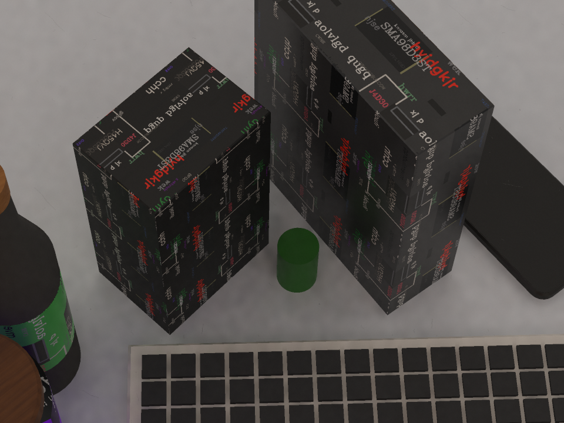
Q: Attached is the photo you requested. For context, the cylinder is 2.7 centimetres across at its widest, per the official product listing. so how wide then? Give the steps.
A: Actual size ≈ 2.7 cm (your figure)
No estimate is needed, so the answer is 2.7 cm.
